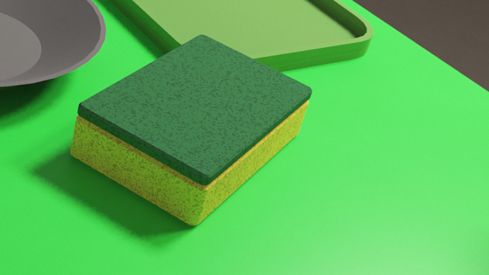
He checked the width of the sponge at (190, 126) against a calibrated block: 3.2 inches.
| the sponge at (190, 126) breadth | 3.2 inches |
